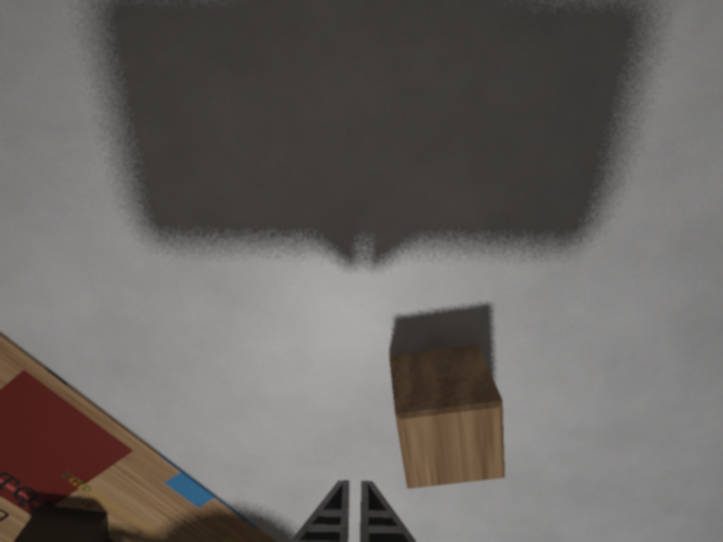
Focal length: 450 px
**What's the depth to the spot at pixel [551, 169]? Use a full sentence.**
Along the camera's viewing axis, the spot at pixel [551, 169] is 6.1 inches out.

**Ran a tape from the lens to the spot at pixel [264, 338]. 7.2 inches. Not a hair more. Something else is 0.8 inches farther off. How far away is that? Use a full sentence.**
That would be 8 inches.

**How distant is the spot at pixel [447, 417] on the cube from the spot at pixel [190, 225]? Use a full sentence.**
The spot at pixel [447, 417] on the cube and the spot at pixel [190, 225] are 4.5 inches apart.

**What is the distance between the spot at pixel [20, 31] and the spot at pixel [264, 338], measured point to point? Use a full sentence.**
Going straight from the spot at pixel [20, 31] to the spot at pixel [264, 338] covers 5 inches.

